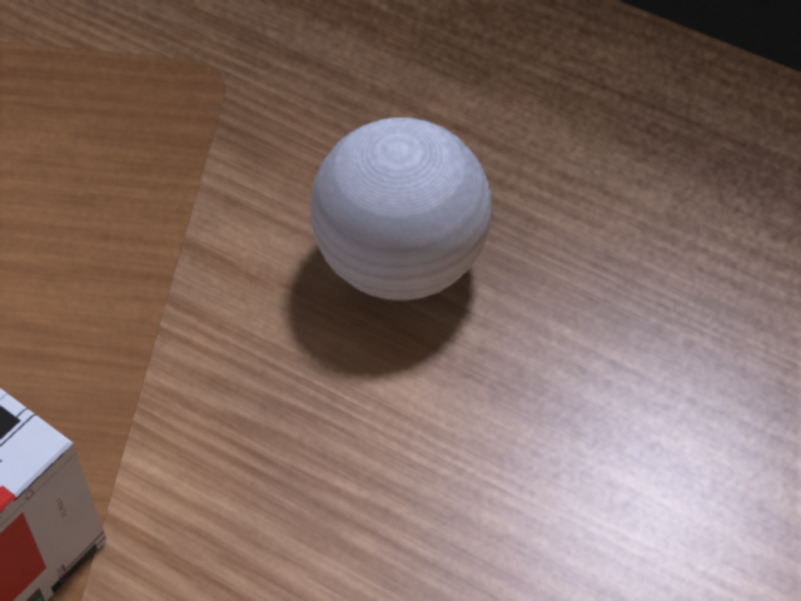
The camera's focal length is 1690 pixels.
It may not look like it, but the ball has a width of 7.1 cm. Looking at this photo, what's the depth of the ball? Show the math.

True span = 7.1 cm (your figure)
Endpoints: (337, 145), (464, 272)
Span in pixels = √((464 − 337)² + (272 − 145)²) = 180 px
Depth = focal length × true span ÷ span in pixels = 1690 × 7.1 ÷ 180 = 66.7 cm
